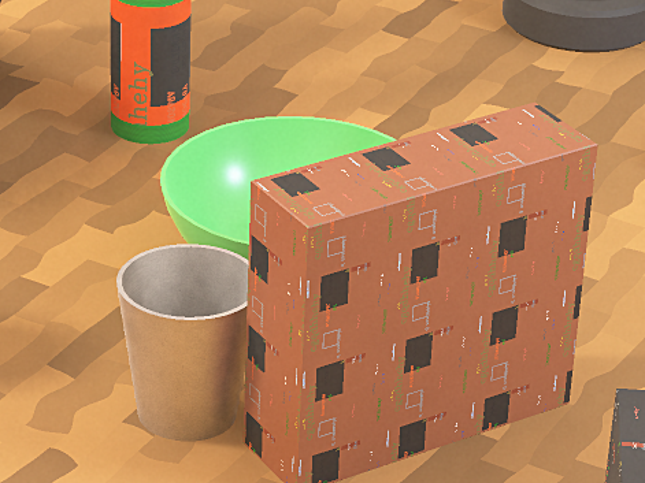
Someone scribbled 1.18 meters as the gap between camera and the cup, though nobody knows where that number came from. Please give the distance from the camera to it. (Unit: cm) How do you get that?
True span ≈ 7.0 cm
Endpoints: (126, 342), (245, 342)
Span in the image = 245 − 126 = 119 px
Focal length ≈ 2590 px
Depth = focal length × true span ÷ span in the image = 2590 × 7.0 ÷ 119 = 152.4 cm
